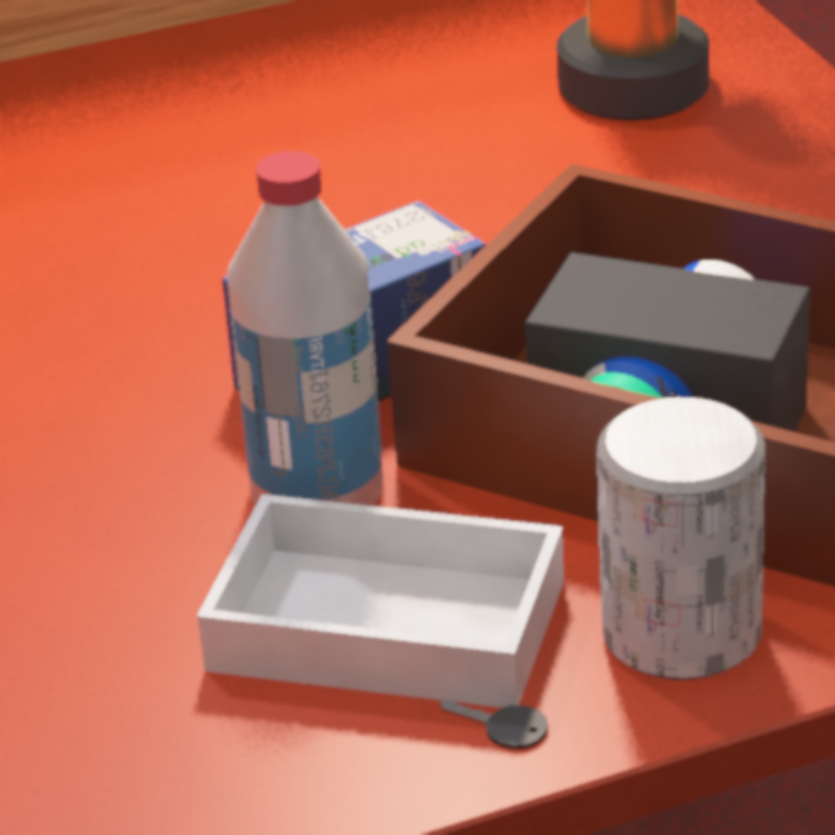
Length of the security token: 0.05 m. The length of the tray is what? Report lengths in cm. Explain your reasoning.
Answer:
Depth: about 130.2 cm
Opposite edges: (219, 579), (548, 619)
Apparent size = sqrt((548 - 219)^2 + (619 - 579)^2) = 331 px
Focal length: about 2830 px
Physical size = depth * apparent size / focal length = 130.2 * 331 / 2830 = 15.2 cm
